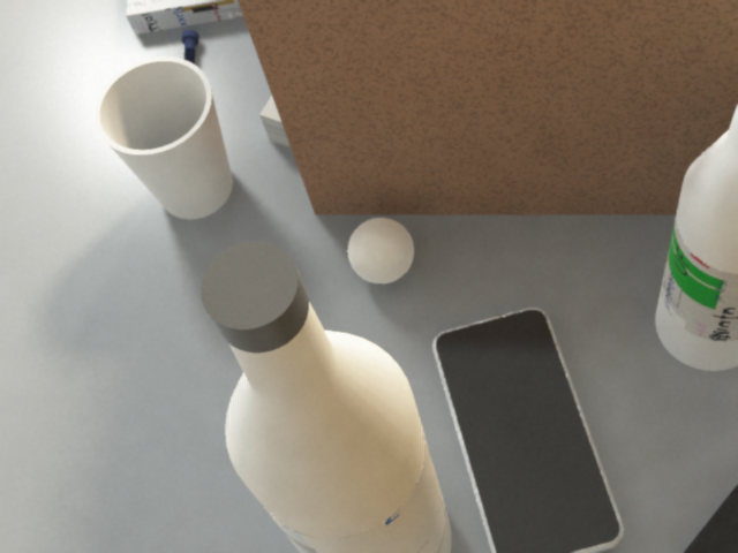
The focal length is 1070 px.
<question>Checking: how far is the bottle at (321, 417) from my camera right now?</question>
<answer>About 374 millimetres</answer>
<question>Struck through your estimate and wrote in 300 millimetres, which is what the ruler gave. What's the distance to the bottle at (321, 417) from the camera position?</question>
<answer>300 millimetres</answer>
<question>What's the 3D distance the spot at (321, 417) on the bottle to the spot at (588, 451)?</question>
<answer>About 203 millimetres</answer>
